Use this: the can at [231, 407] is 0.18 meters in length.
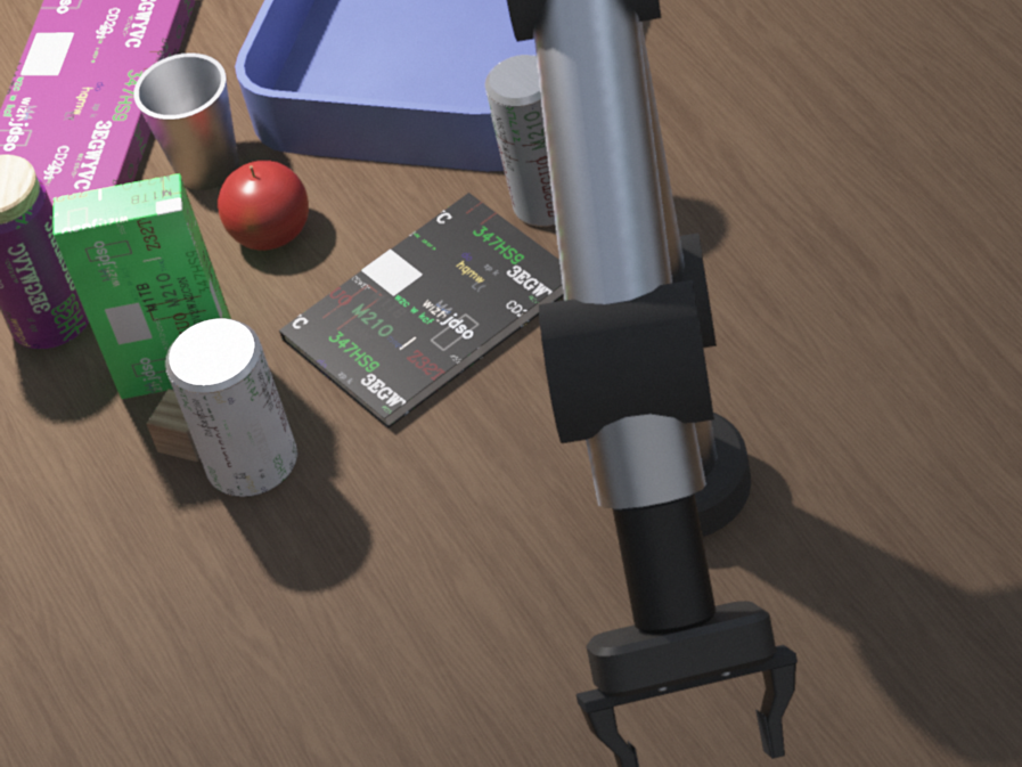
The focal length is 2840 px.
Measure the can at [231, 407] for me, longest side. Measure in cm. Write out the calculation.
Physical size = 18.0 cm (as stated)
No estimate is needed, so the answer is 18.0 cm.
